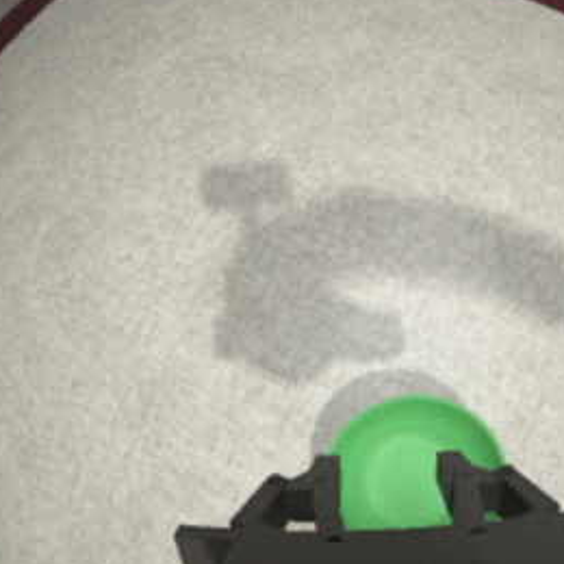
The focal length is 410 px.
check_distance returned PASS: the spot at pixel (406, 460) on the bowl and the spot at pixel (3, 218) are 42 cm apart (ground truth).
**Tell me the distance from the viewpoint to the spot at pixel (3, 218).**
34.9 cm

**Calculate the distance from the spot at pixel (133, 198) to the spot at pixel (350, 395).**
22.1 cm

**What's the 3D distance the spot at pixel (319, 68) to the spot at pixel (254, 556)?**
34.5 cm

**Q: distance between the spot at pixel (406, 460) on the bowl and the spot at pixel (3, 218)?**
42 cm

